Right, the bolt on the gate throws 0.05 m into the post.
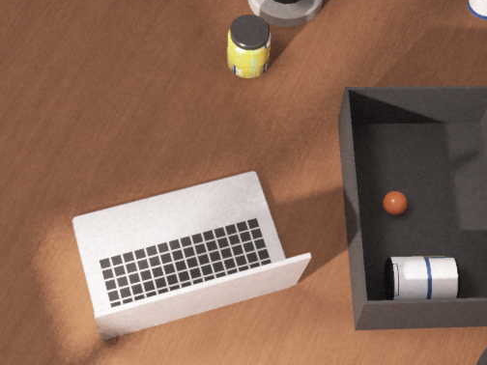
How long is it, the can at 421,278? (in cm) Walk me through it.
Distance ≈ 170.3 cm
Opposite edges: (384, 278), (459, 276)
Size in the image = √((459 − 384)² + (278 − 276)²) = 75 px
Focal length ≈ 1080 px
Actual size = distance × size in the image ÷ focal length = 170.3 × 75 ÷ 1080 = 11.8 cm
